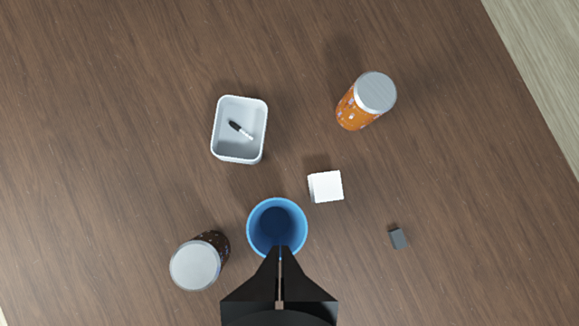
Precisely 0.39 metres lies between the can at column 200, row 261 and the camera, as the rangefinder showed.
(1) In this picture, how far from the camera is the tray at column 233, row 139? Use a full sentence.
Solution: The tray at column 233, row 139 has a depth from the camera of 0.532 metres.
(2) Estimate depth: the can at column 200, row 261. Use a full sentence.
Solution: The z-distance from the camera to the can at column 200, row 261 is 0.39 metres.
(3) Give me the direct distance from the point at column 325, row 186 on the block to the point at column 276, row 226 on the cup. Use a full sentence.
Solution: Between the point at column 325, row 186 on the block and the point at column 276, row 226 on the cup, the distance is 0.114 metres.
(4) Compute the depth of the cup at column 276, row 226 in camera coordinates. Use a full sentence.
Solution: Seen from the camera, the cup at column 276, row 226 lies at a depth of 0.52 metres.
